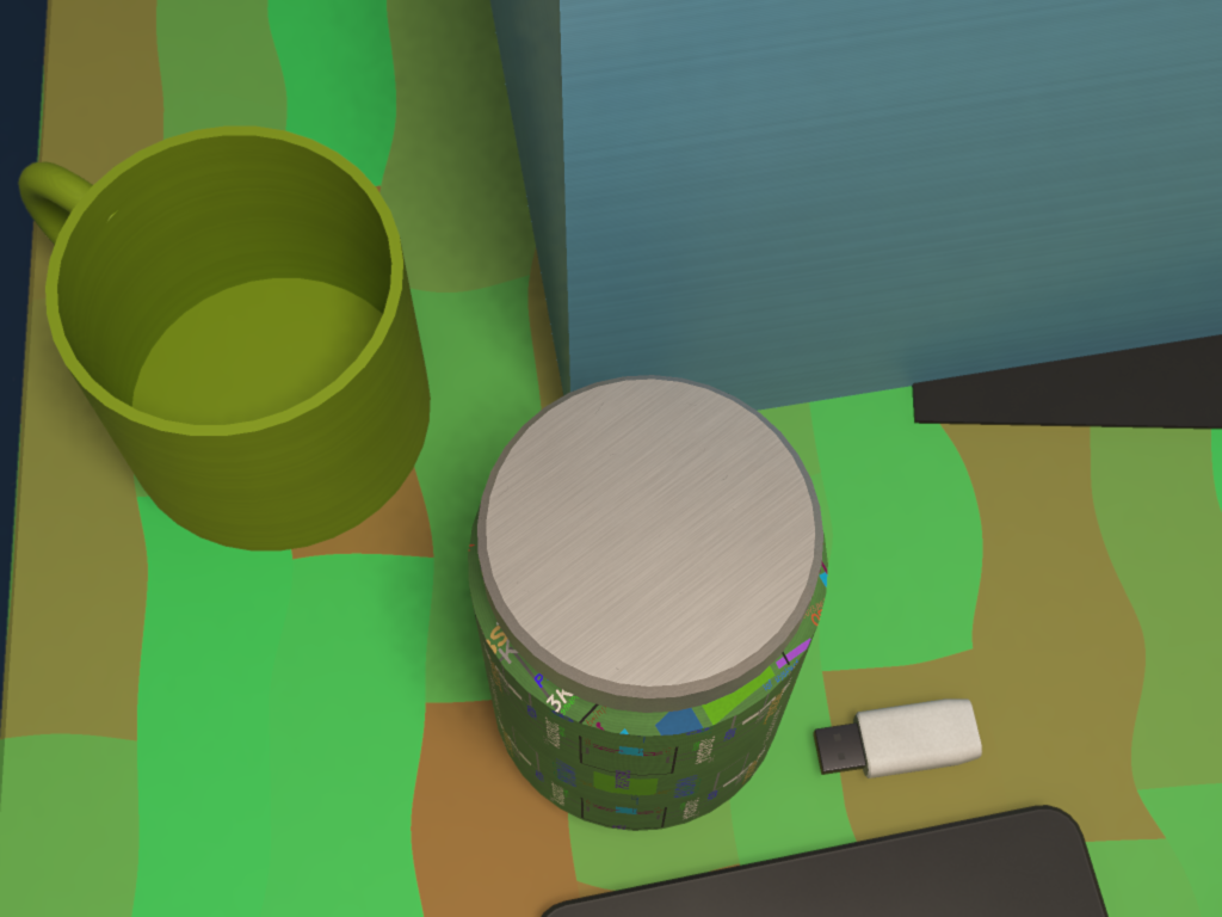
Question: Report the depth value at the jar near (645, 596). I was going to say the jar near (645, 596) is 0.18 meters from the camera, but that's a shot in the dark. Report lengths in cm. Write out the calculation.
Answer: Real size ≈ 7.8 cm
Opposite edges: (479, 635), (827, 565)
Apparent size = √((827 − 479)² + (635 − 565)²) = 355 px
Focal length ≈ 1710 px
Depth = focal length × real size / apparent size = 1710 × 7.8 / 355 = 37.6 cm
